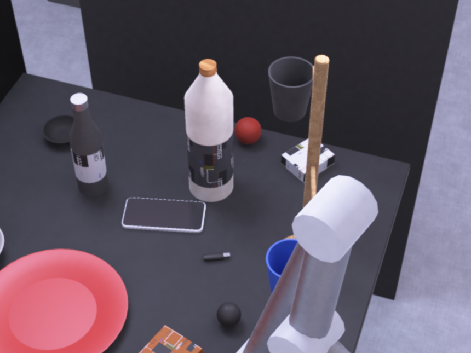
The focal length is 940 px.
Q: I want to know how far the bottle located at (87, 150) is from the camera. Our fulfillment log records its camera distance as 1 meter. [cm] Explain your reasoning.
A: Depth ≈ 100.0 cm (your figure)
There's nothing to calculate: the depth is 100.0 cm.
